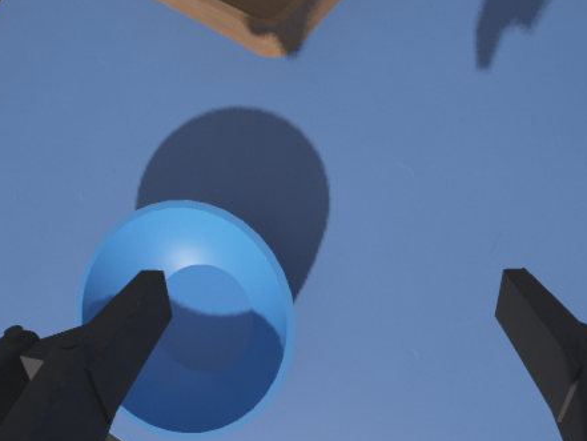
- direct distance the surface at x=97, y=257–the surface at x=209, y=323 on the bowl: 56 mm
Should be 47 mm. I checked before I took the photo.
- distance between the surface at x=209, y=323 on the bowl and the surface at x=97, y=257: 47 mm
